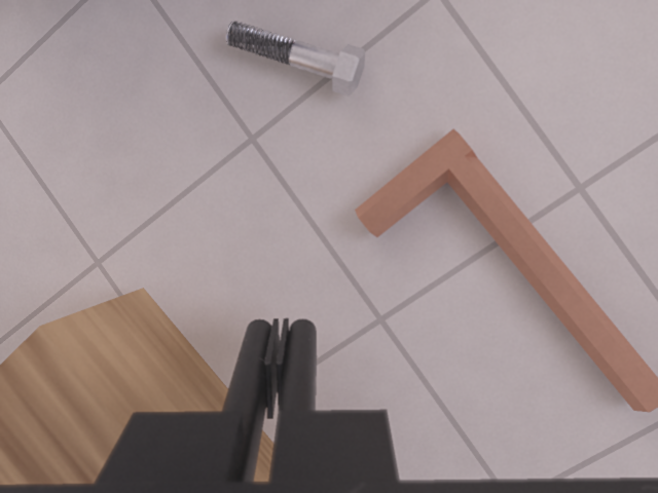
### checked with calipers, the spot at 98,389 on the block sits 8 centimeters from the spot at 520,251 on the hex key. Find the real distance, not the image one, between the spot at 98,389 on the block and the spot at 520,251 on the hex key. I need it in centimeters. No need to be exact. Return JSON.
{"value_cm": 8}

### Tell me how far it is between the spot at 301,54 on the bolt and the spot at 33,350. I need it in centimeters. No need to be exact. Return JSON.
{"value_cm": 7}

